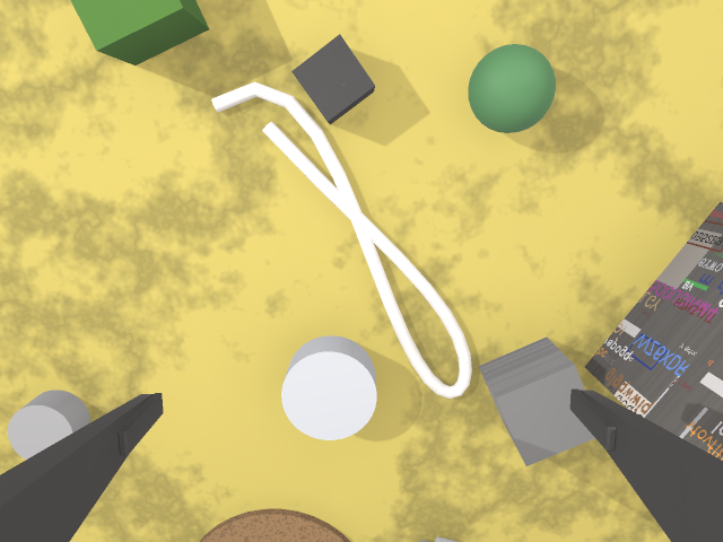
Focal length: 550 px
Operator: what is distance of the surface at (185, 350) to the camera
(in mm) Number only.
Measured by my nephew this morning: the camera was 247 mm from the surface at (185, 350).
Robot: 247
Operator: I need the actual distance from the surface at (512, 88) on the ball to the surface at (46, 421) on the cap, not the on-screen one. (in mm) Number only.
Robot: 232
